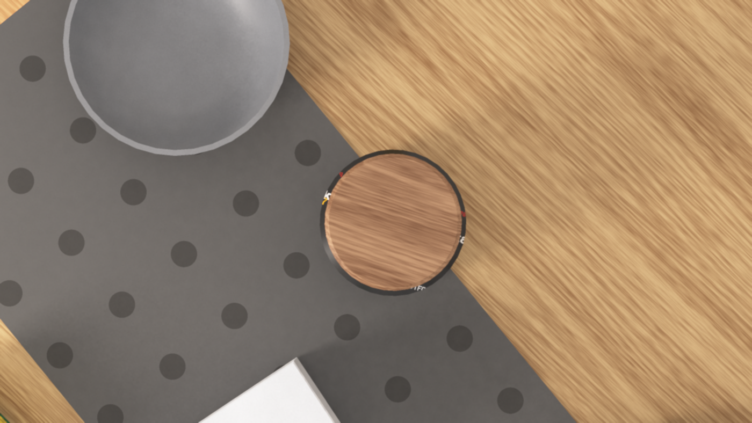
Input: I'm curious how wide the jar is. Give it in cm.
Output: 7.3
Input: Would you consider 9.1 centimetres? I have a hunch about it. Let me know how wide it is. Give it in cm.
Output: 7.3
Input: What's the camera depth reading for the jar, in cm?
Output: 114.9
